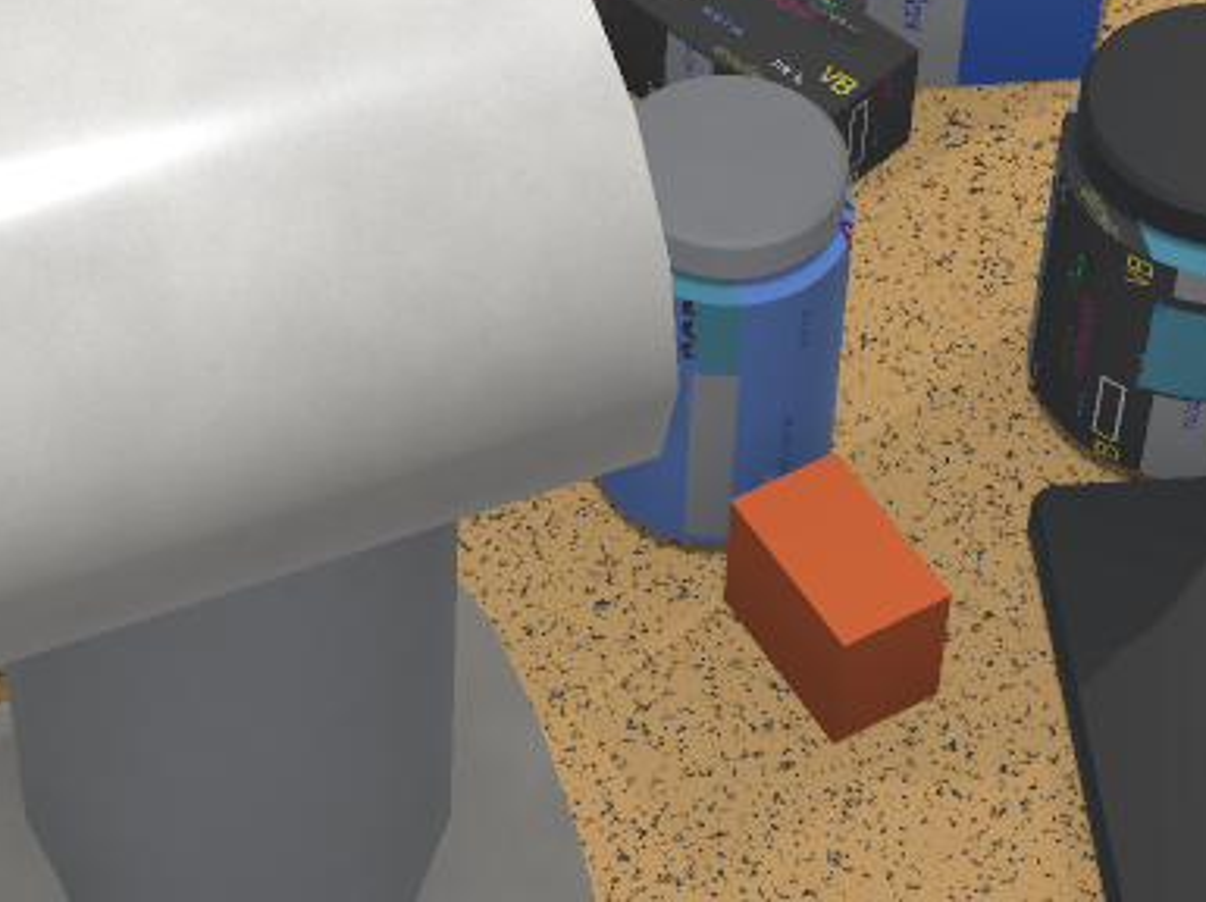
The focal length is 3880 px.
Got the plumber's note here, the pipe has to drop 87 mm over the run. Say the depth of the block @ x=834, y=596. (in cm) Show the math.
True size ≈ 6.8 cm
Endpoints: (756, 490), (917, 702)
Size in the image = sqrt((917 - 756)^2 + (702 - 490)^2) = 266 px
Distance from the camera = focal length * true size / size in the image = 3880 * 6.8 / 266 = 99.2 cm
